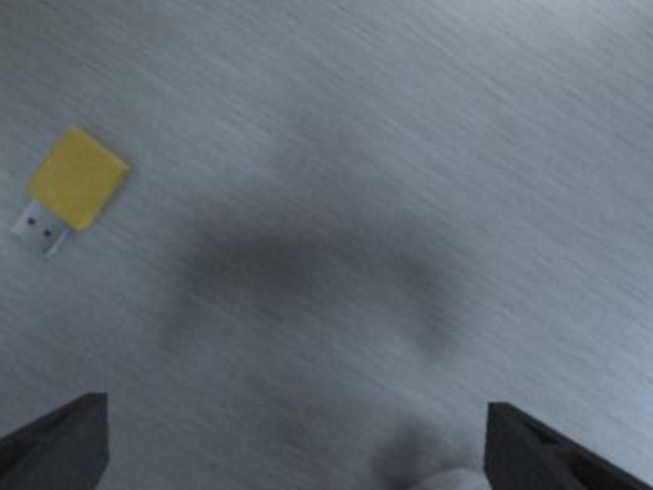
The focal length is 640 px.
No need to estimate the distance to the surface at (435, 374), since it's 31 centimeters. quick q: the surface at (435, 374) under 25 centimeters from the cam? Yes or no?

no

